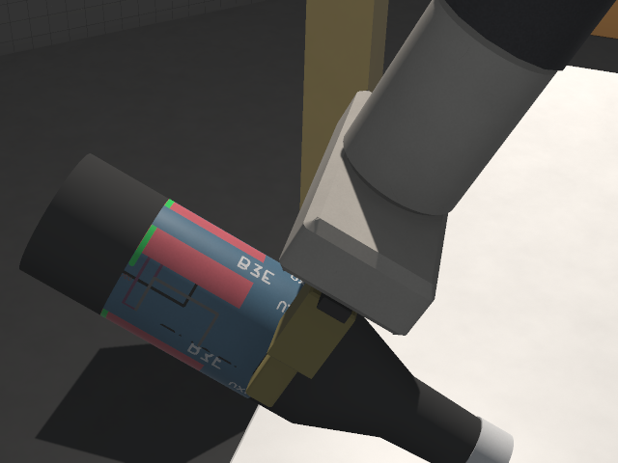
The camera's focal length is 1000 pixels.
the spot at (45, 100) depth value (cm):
269
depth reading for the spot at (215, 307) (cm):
42
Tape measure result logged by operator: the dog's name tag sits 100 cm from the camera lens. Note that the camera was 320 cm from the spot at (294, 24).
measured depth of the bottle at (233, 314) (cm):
43
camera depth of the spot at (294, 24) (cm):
320
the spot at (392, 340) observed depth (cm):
84
